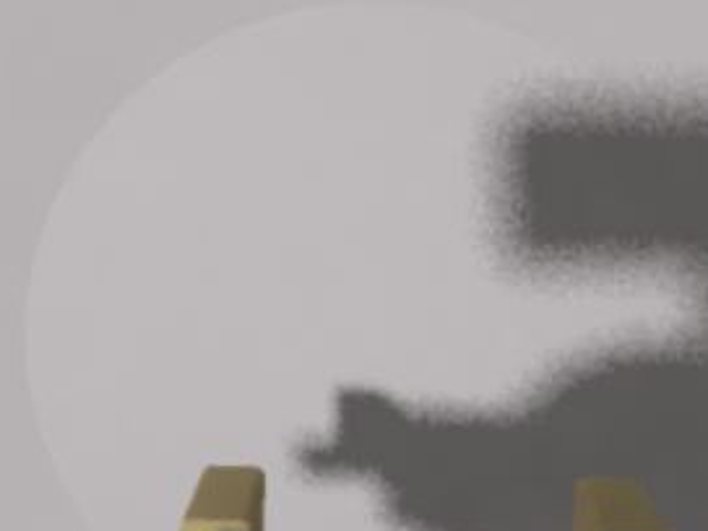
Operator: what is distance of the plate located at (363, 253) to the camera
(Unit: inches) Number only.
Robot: 8.4
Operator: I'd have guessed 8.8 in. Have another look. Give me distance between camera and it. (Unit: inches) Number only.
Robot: 8.4
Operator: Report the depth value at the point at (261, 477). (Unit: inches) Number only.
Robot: 5.9
